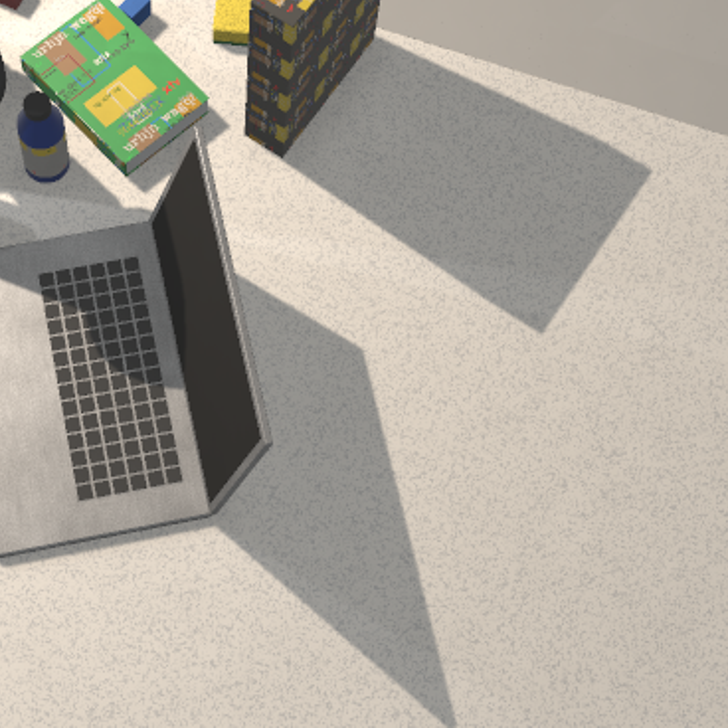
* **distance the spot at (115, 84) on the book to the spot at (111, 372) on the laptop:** 1.1 ft
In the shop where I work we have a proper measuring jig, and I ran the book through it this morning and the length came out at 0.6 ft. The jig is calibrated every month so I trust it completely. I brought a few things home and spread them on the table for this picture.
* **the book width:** 0.4 ft
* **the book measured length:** 0.6 ft
